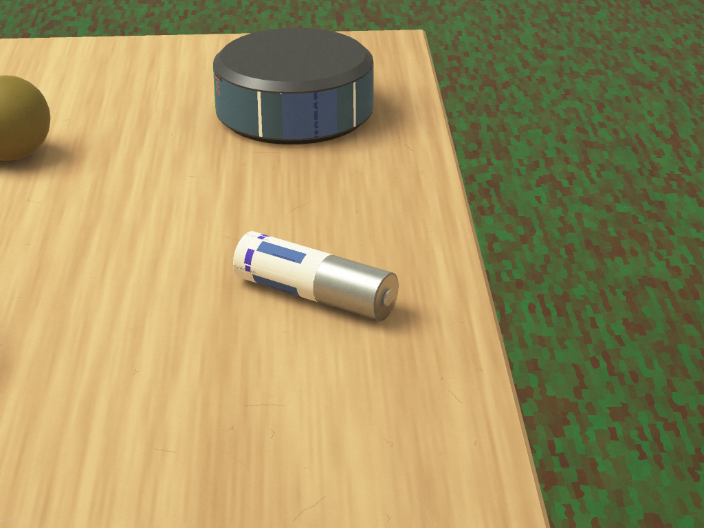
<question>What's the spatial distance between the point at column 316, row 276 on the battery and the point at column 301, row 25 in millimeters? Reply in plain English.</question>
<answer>approx 3034 millimetres</answer>
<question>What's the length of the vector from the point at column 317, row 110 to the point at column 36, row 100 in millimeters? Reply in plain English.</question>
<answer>It's about 140 millimetres.</answer>
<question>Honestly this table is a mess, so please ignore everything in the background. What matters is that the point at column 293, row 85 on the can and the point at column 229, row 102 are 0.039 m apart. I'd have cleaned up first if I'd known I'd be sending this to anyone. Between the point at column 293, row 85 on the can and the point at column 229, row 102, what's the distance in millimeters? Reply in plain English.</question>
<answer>It's 39 millimetres, as stated.</answer>
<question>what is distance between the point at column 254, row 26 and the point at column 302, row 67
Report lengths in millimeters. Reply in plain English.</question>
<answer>Straight line: 2901 millimetres.</answer>
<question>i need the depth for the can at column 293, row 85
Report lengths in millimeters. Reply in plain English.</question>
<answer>It's 730 millimetres away.</answer>
